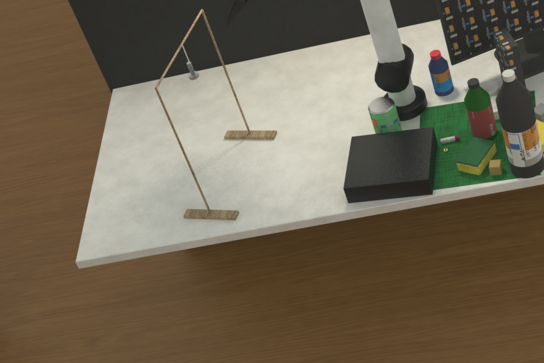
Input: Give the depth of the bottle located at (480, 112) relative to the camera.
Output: ~3.36 m
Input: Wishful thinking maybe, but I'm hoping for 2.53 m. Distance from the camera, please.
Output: ~3.36 m
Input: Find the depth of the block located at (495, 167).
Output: ~3.3 m
